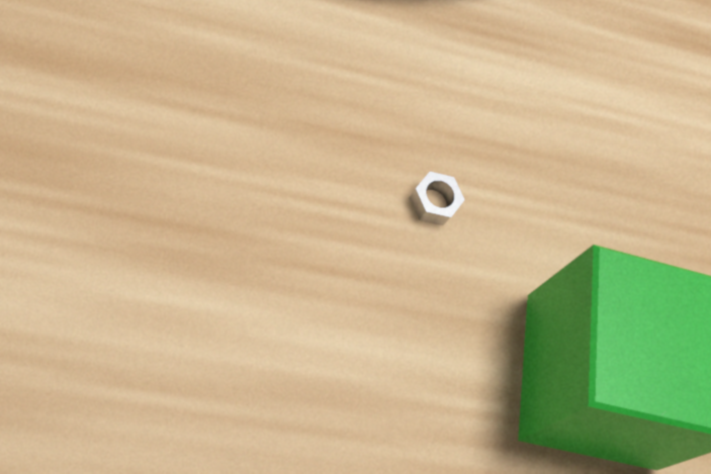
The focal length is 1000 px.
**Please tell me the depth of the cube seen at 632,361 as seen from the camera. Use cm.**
About 18cm

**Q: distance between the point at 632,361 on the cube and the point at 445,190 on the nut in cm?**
About 5.8cm

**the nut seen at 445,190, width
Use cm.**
About 1.2cm

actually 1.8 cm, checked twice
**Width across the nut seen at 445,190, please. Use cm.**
1.8cm

